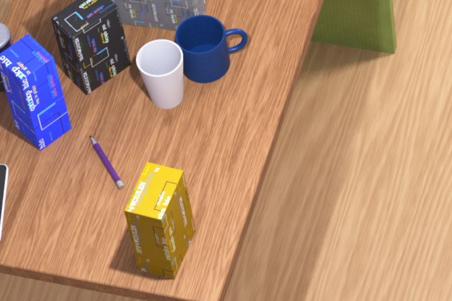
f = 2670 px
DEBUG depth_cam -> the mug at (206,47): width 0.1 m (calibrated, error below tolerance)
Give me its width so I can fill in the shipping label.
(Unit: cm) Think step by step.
True size ≈ 10.0 cm (as stated)
So the width is 10.0 cm.
